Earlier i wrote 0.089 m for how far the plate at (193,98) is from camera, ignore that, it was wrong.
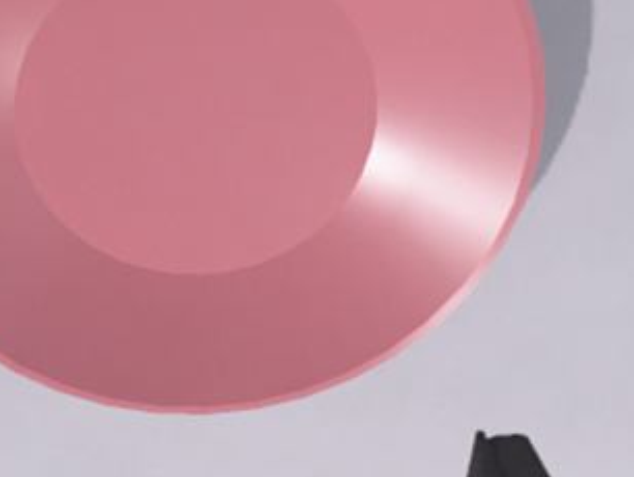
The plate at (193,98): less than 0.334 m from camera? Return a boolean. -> True
